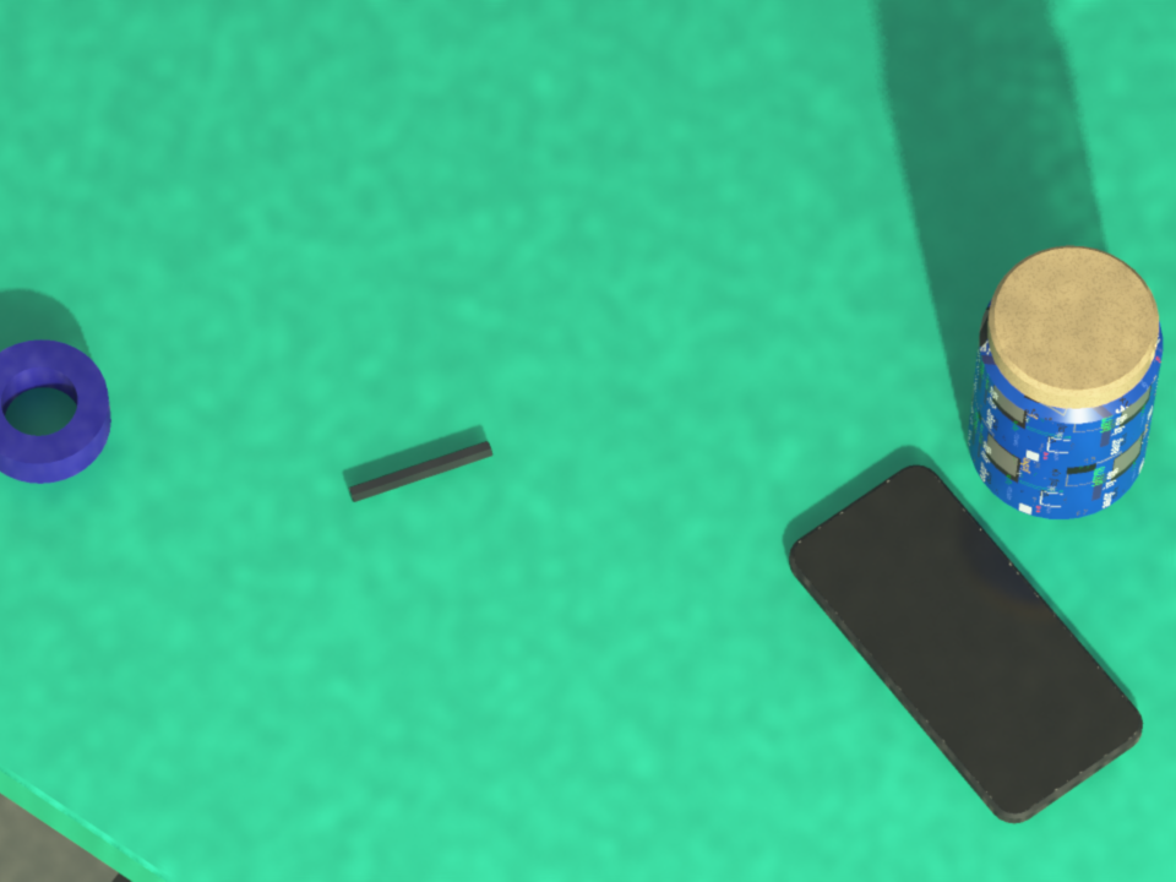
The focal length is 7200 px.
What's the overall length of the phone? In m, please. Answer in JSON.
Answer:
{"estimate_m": 0.15}
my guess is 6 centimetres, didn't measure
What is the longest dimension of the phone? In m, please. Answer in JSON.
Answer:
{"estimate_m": 0.15}
